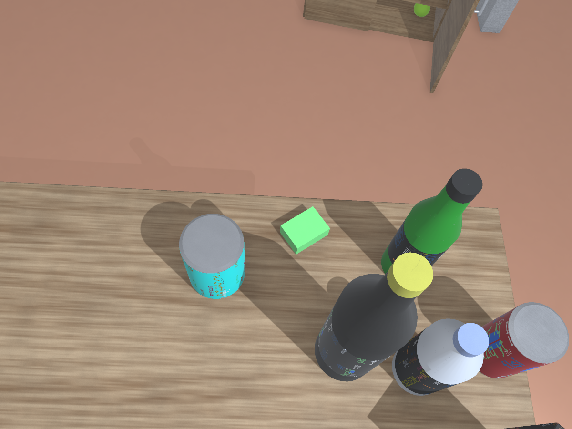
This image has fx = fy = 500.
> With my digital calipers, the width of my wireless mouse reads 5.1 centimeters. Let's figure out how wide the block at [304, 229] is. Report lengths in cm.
around 5.9 centimeters
